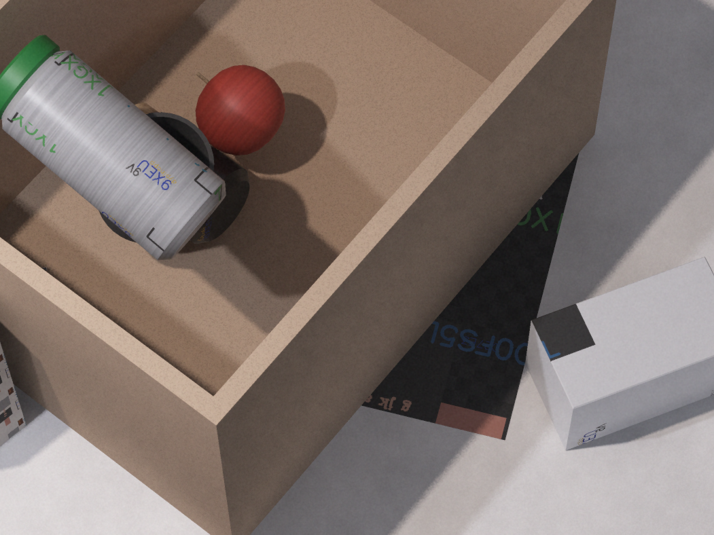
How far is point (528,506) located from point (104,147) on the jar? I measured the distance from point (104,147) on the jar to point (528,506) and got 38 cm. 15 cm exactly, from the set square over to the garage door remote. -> 38 cm.
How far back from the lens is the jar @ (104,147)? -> About 159 cm.
